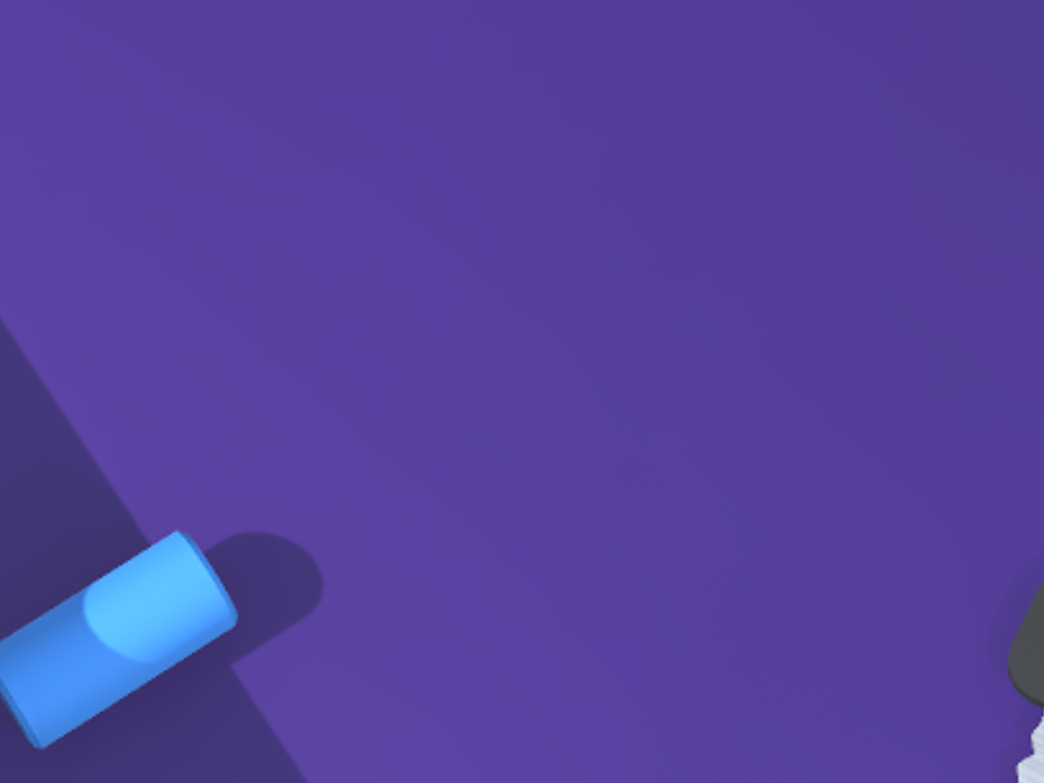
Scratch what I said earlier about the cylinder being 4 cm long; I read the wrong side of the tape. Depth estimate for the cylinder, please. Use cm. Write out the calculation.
Actual size ≈ 4.2 cm
Opposite edges: (5, 705), (213, 574)
Apparent size = √((213 − 5)² + (705 − 574)²) = 246 px
Focal length ≈ 4280 px
Distance = focal length × actual size / apparent size = 4280 × 4.2 / 246 = 73.1 cm
